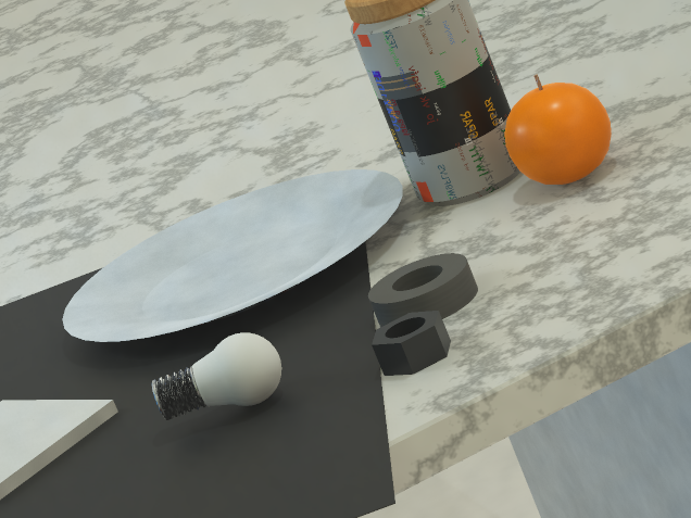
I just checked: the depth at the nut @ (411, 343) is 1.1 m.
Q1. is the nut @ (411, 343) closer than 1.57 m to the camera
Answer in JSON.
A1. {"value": true}

